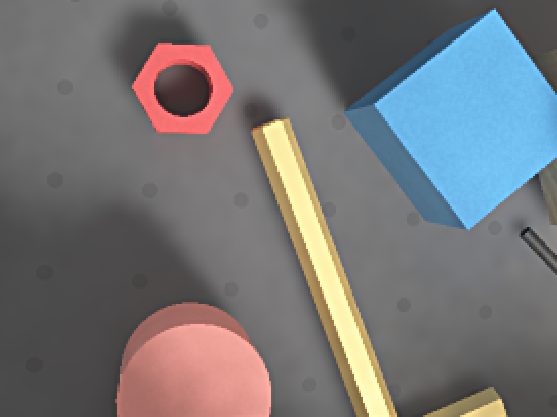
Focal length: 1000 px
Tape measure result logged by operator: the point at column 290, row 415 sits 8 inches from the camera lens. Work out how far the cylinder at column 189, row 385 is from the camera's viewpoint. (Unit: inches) 7
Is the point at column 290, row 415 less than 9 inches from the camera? yep
